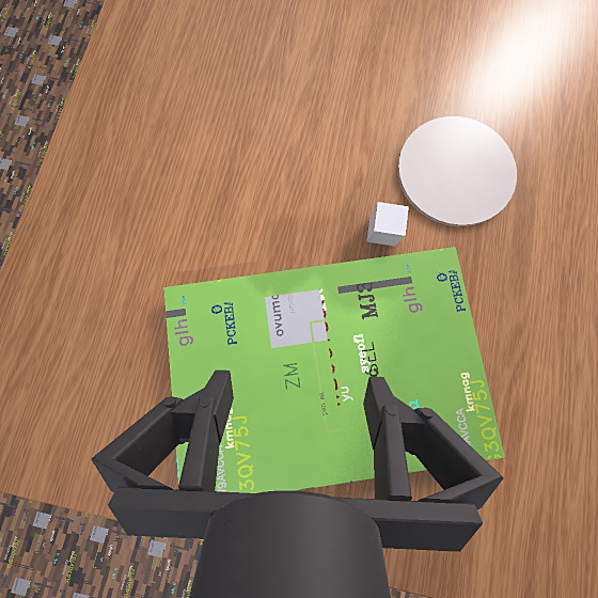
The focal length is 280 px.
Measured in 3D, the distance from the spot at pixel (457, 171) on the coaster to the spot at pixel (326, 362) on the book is 19.5 cm.
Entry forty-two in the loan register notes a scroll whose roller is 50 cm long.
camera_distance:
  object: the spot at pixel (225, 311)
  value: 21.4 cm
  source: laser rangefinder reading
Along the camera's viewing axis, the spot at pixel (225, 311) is 21.4 cm out.
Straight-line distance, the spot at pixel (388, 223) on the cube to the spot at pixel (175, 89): 22.6 cm.
